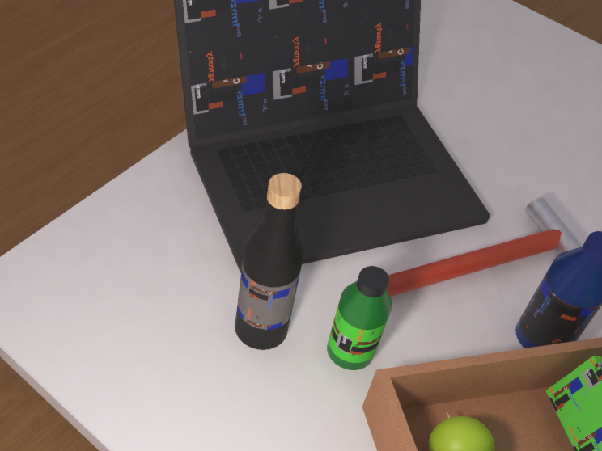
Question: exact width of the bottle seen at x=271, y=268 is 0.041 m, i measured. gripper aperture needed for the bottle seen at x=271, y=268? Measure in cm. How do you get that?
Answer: Actual size = 4.1 cm (your figure)
No estimate is needed, so the answer is 4.1 cm.
